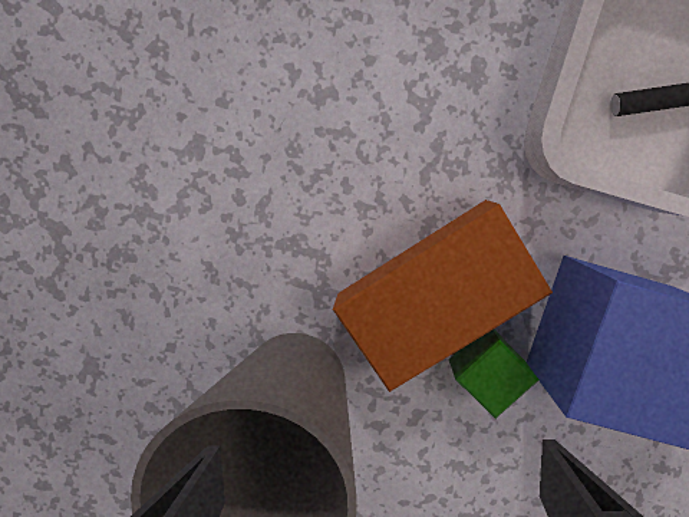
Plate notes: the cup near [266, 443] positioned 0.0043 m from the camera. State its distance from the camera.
About 0.249 m, going by the photo. Is 0.0043 m a typo?
